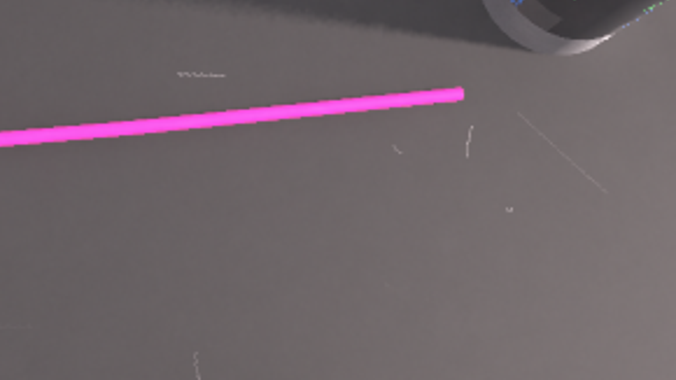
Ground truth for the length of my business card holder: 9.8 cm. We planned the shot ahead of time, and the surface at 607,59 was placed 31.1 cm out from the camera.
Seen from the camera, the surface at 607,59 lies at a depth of 31.1 cm.
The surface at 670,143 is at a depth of 31.1 cm.
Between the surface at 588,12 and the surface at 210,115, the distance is 11.8 cm.
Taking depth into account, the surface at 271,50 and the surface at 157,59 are 3.7 cm apart.
